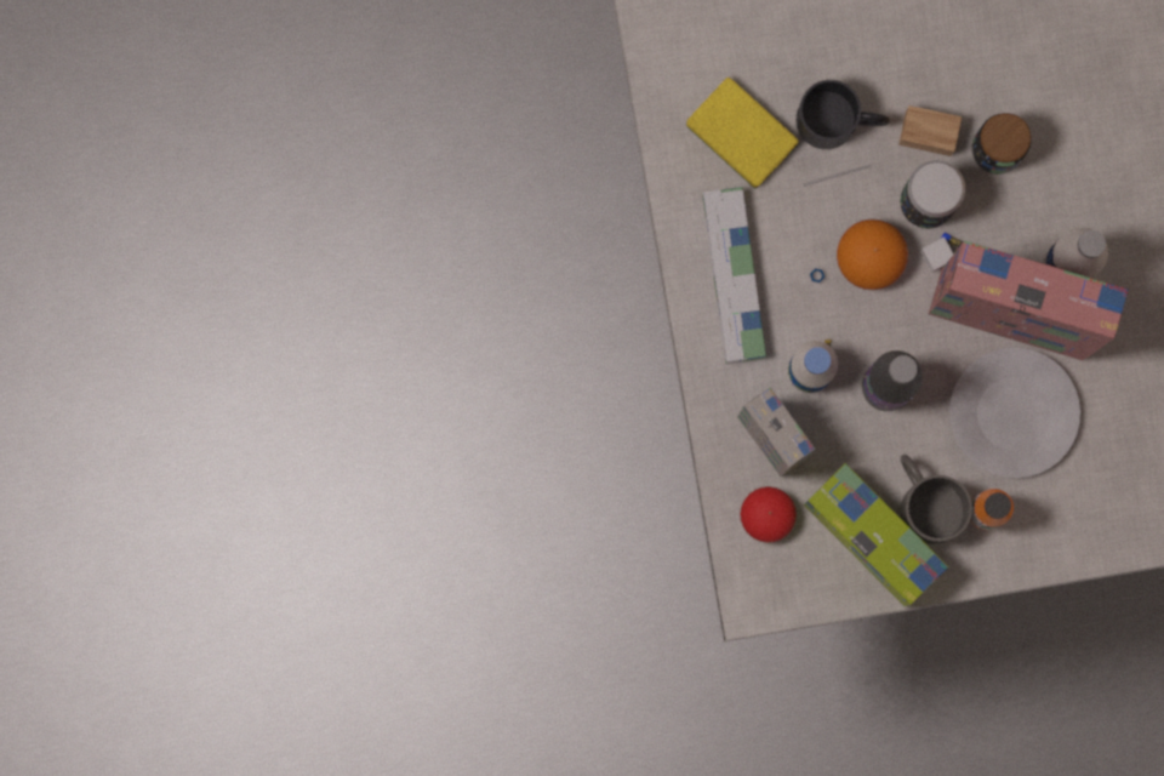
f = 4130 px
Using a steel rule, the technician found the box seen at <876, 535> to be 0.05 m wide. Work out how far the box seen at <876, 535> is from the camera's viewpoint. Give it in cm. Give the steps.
Real span ~ 5.0 cm (your figure)
Endpoints: (855, 556), (896, 515)
Apparent span = sqrt((896 - 855)**2 + (556 - 515)**2) = 58 px
Distance = focal length * real span / apparent span = 4130 * 5.0 / 58 = 356.0 cm
